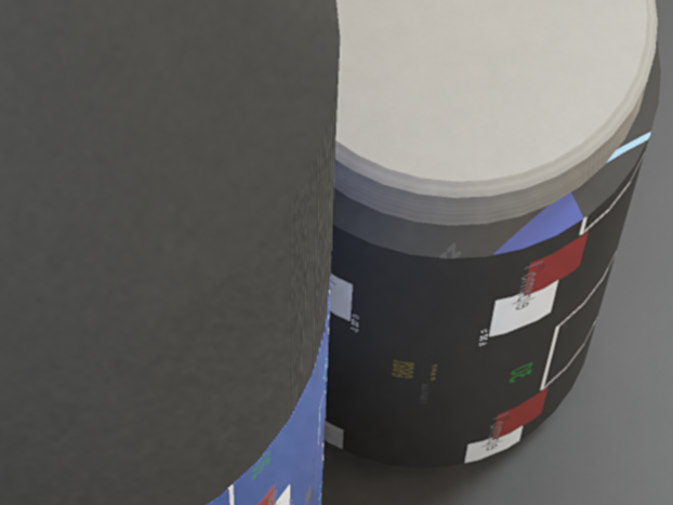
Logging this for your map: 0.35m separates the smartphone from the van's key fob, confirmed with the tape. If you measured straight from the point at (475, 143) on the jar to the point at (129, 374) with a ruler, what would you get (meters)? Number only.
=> 0.123
